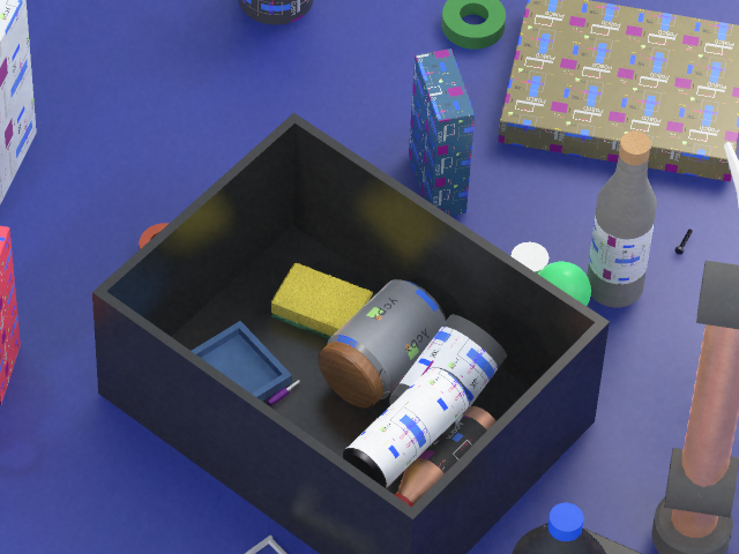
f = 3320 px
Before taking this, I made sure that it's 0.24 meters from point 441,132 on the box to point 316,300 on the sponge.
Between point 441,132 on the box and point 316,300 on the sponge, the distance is 0.24 meters.
